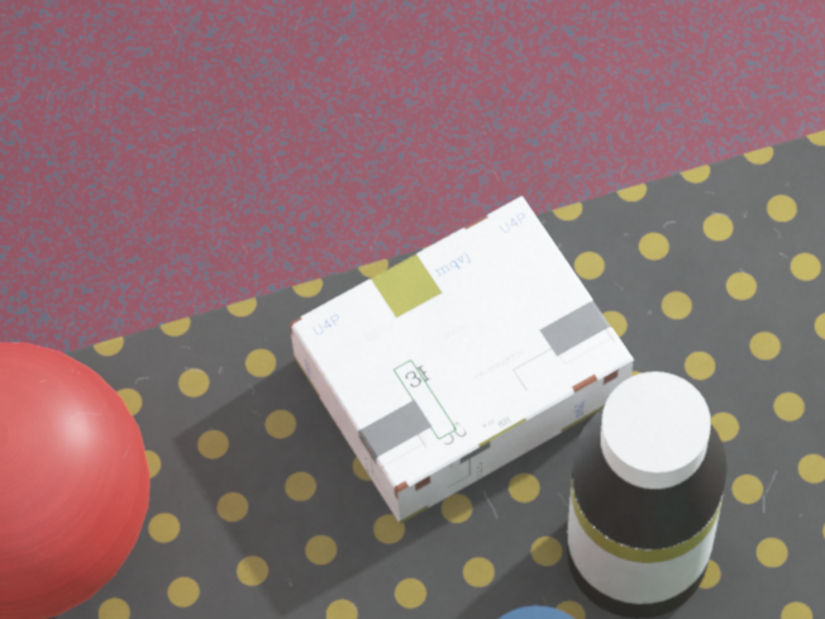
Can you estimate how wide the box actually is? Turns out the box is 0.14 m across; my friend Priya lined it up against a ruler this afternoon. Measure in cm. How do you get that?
Actual span: about 14.0 cm, as given
There's nothing to calculate: the width is 14.0 cm.
